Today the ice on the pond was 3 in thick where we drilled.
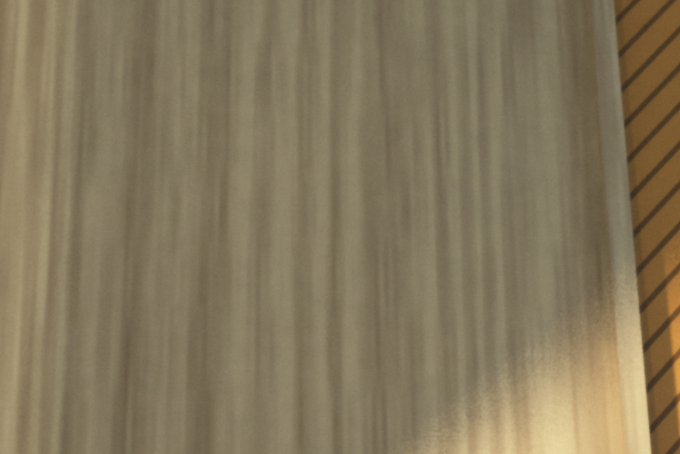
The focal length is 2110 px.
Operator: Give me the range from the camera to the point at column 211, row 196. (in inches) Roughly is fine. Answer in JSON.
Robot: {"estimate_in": 26}
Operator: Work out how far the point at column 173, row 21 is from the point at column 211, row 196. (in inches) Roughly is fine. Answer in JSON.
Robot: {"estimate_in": 3}
